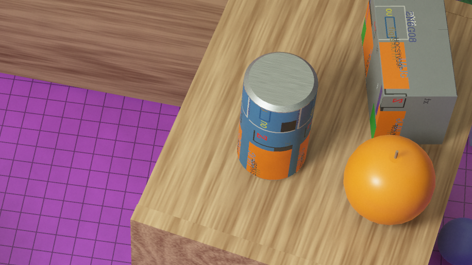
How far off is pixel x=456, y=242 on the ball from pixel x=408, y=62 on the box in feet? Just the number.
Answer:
1.2
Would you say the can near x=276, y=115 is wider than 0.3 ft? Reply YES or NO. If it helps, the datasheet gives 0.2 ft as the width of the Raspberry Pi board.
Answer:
NO
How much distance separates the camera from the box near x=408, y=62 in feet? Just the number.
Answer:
4.3
